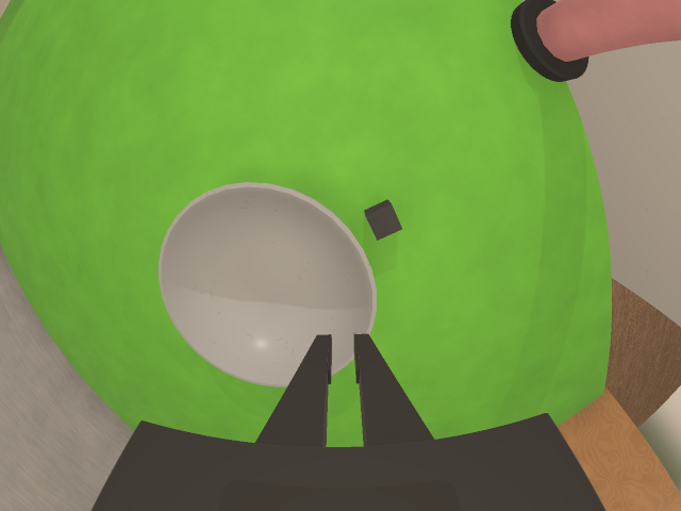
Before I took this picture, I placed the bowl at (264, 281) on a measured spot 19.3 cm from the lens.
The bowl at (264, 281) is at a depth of 19.3 cm.
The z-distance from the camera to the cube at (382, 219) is 16.2 cm.
